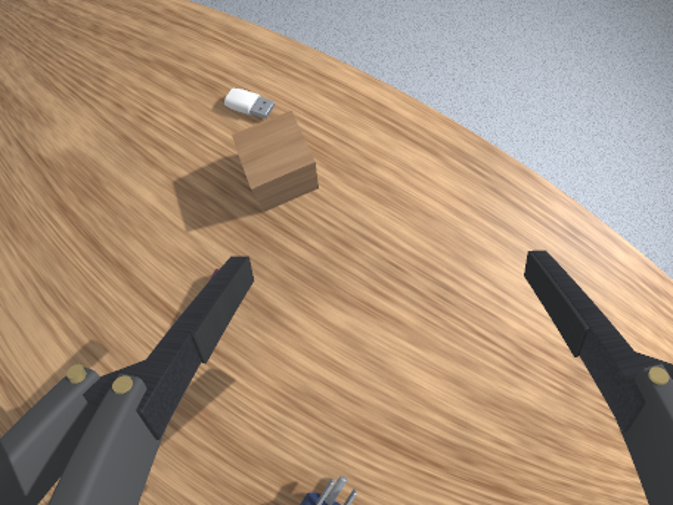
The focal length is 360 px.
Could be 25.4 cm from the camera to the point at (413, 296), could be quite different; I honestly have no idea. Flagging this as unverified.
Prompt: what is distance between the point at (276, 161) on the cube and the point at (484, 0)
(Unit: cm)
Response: 159.3

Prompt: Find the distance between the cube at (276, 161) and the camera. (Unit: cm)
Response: 17.3

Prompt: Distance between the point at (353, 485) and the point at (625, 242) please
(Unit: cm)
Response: 24.5

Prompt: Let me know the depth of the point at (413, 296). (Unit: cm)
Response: 19.3

